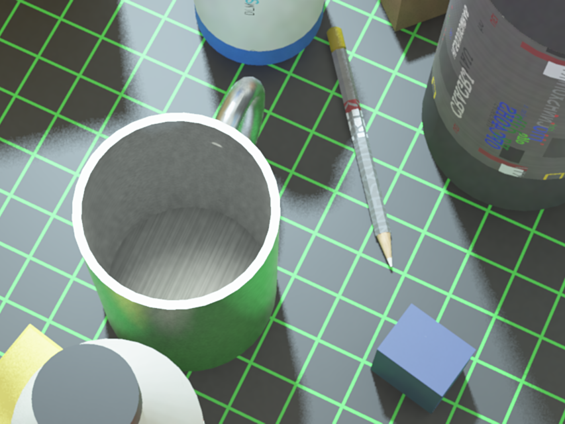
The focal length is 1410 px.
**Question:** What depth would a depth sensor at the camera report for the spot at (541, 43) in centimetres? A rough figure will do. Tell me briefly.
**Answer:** Roughly 47cm.

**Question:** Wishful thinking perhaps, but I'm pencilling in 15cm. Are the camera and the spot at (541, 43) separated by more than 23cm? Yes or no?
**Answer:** Yes

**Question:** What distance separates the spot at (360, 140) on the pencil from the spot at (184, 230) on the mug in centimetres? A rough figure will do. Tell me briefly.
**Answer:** Somewhere around 9cm.

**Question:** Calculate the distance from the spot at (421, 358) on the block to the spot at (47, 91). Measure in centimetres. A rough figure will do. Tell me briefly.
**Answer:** Just about 21cm.

